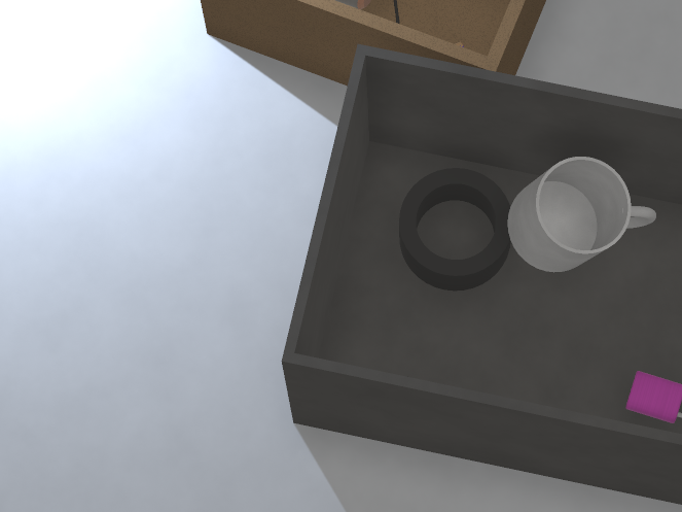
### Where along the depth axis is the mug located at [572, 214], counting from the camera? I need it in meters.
about 2.3 meters

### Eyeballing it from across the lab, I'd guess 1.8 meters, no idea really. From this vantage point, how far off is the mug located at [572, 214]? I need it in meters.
about 2.3 meters

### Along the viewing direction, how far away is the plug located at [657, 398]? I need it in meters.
about 2.26 meters

